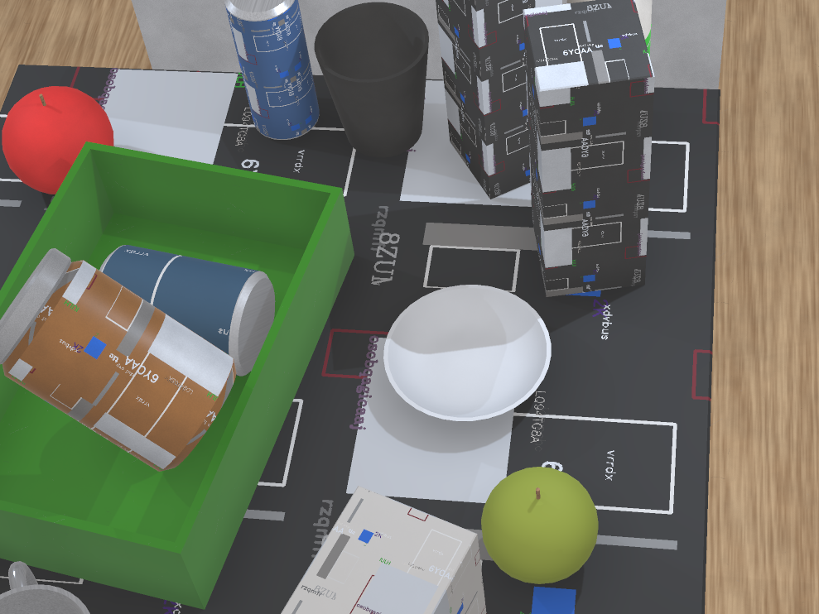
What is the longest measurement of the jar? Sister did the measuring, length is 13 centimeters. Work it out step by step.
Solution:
True size ≈ 13.0 cm (given)
No estimate is needed, so the answer is 13.0 cm.
